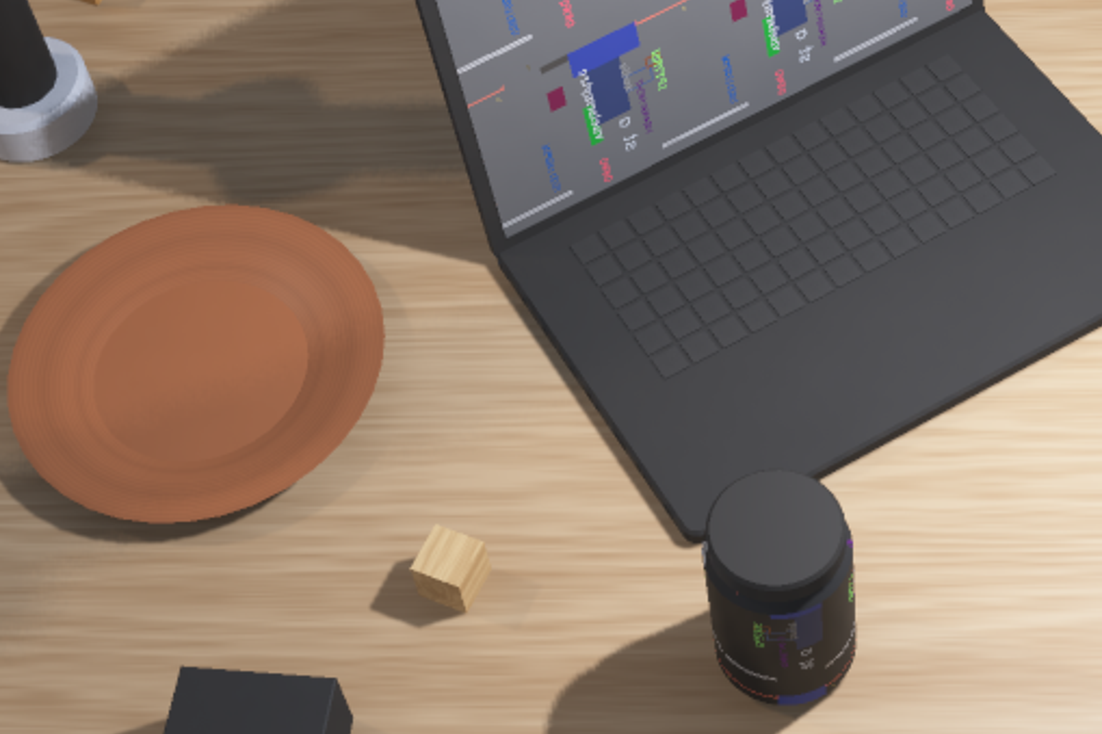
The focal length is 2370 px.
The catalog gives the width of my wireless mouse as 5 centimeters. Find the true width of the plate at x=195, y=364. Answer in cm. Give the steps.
Distance from the camera ≈ 135.9 cm
Opposite edges: (13, 424), (377, 303)
Span in pixels = √((377 − 13)² + (424 − 303)²) = 384 px
Physical span = distance from the camera × span in pixels / focal length = 135.9 × 384 / 2370 = 22.0 cm
